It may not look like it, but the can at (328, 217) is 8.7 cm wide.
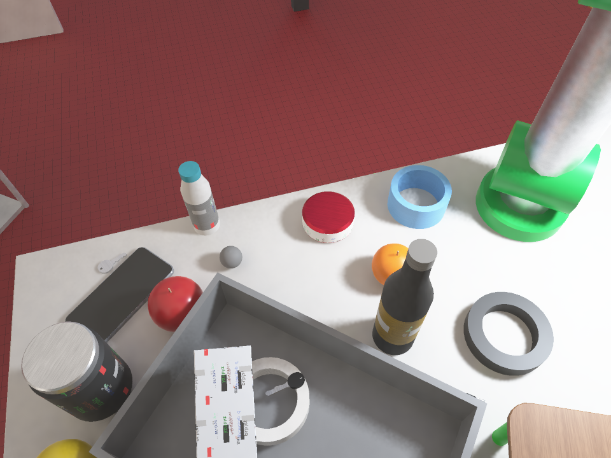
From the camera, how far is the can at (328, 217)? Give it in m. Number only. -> 0.822
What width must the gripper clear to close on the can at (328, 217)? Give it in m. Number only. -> 0.087
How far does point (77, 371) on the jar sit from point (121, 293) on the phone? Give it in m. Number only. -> 0.216
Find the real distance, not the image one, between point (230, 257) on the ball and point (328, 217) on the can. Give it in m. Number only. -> 0.176
